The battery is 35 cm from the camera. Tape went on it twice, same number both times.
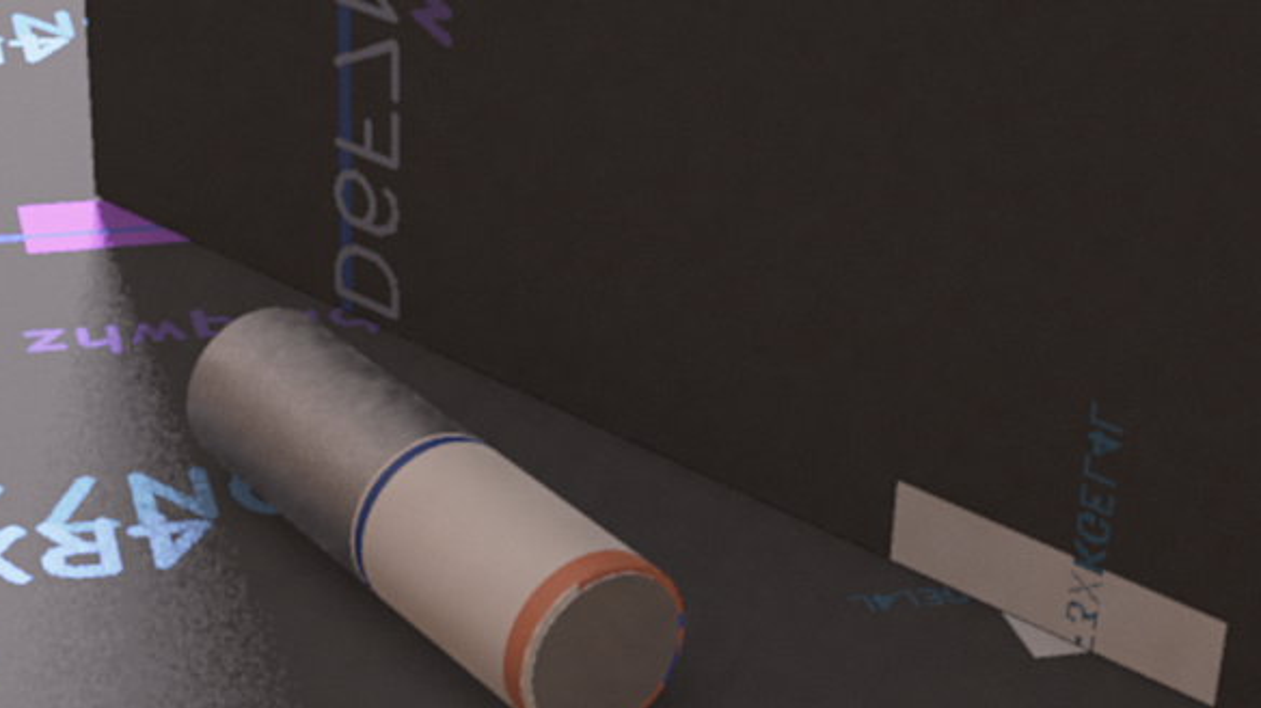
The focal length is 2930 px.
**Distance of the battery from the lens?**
The stated value is 35 cm.

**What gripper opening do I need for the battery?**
2 cm

